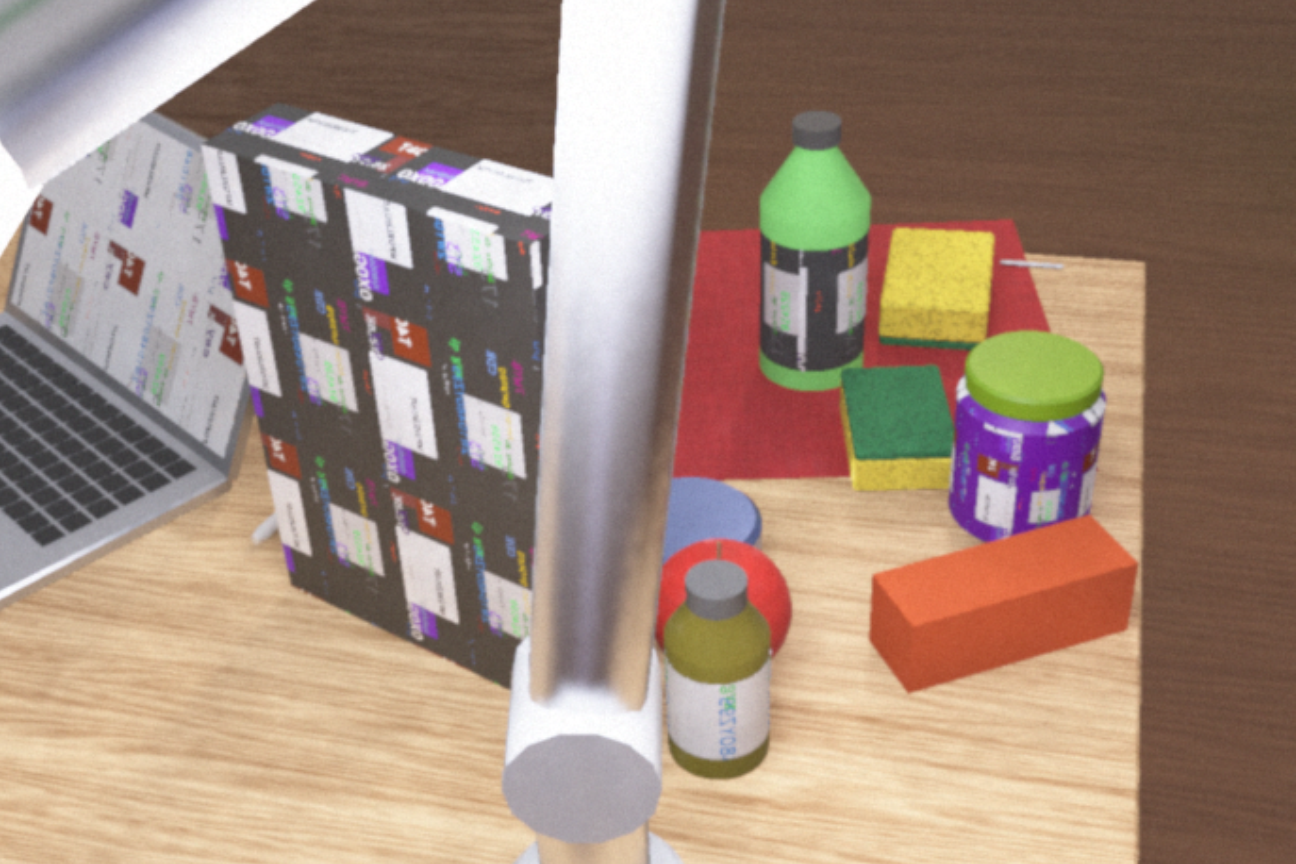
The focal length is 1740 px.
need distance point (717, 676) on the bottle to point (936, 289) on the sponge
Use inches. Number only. 17.9
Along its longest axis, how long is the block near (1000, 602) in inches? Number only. 5.7
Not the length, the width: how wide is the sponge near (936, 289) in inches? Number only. 2.7
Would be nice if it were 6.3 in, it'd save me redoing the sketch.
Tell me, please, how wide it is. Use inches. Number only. 2.7
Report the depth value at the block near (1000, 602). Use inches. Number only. 35.5
